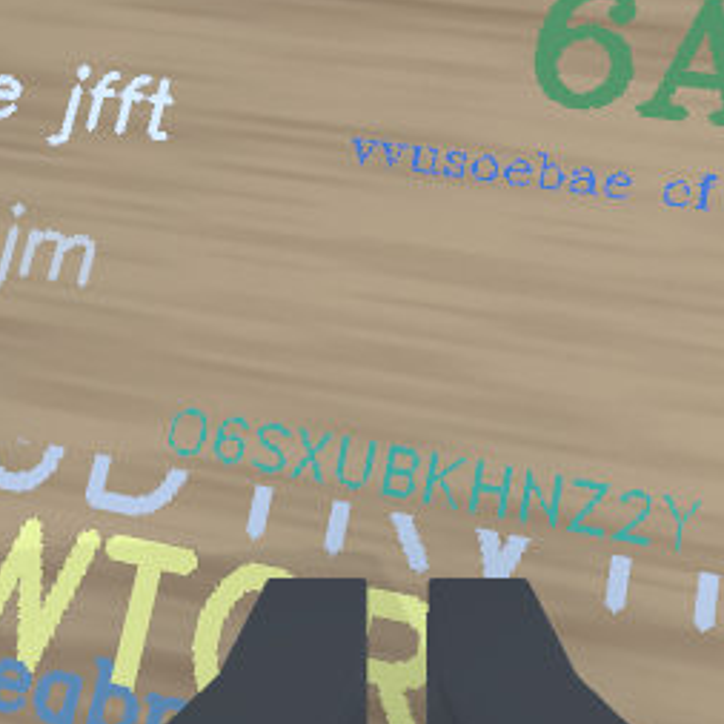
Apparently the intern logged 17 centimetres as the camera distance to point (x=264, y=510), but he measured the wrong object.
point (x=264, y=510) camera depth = 14.6 centimetres.
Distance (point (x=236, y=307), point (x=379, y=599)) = 3.6 centimetres.
